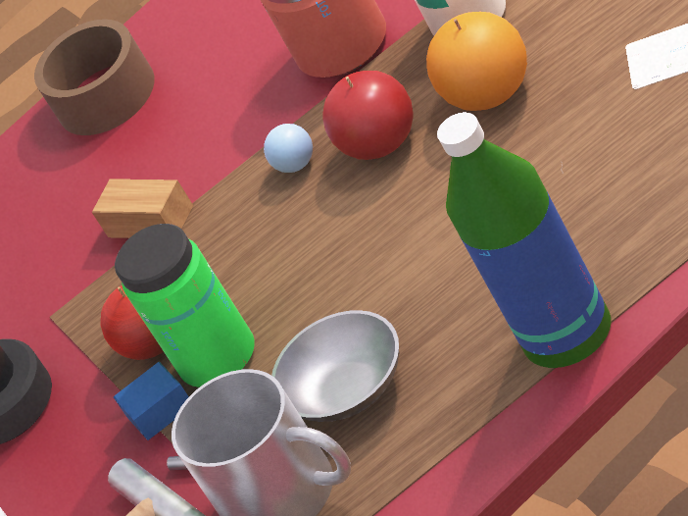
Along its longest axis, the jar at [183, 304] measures 13 centimetres.
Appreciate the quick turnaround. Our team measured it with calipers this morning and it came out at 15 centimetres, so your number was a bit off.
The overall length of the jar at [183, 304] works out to 15 centimetres.
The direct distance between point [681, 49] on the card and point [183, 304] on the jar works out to 51 centimetres.
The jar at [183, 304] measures 7 centimetres across.
